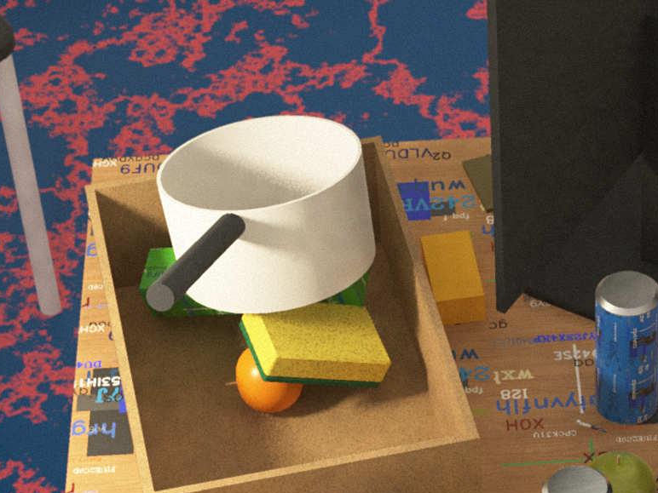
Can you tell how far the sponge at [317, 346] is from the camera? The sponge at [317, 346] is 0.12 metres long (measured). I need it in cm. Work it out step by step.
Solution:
True size ≈ 12.0 cm, as given
Edges: (245, 339), (383, 347)
Size in the image = √((383 − 245)² + (347 − 339)²) = 138 px
Focal length ≈ 2560 px
Depth = focal length × true size / size in the image = 2560 × 12.0 / 138 = 222.6 cm
